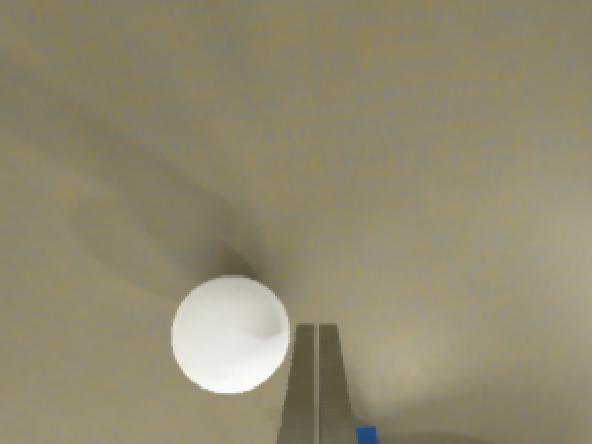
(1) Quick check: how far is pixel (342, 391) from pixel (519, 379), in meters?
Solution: 0.135 m
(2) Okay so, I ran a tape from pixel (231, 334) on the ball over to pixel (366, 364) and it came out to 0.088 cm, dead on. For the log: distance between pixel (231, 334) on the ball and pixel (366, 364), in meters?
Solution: 0.088 cm can't be right. It looks like about 0.088 m.
